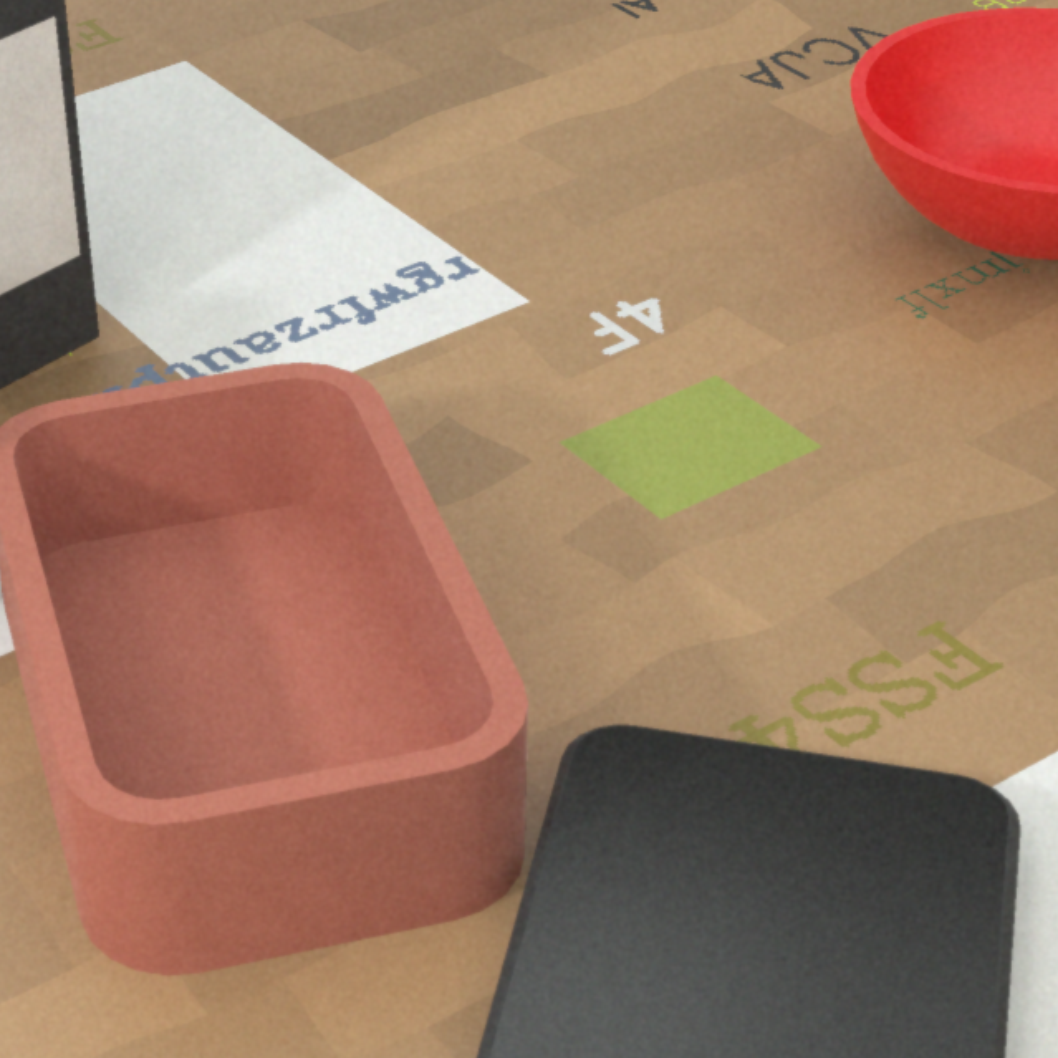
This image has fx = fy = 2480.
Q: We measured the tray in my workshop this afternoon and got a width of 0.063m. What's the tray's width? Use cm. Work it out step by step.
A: Physical size ~ 6.3 cm (as stated)
Answer: 6.3 cm
